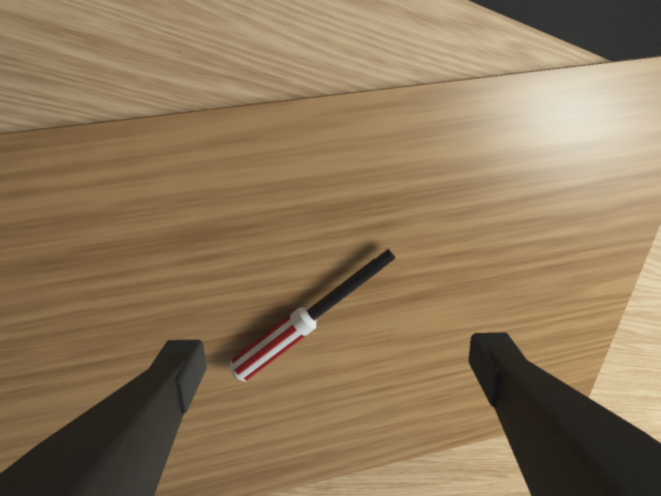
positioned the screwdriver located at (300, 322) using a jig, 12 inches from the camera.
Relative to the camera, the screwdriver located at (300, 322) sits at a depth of 12 inches.
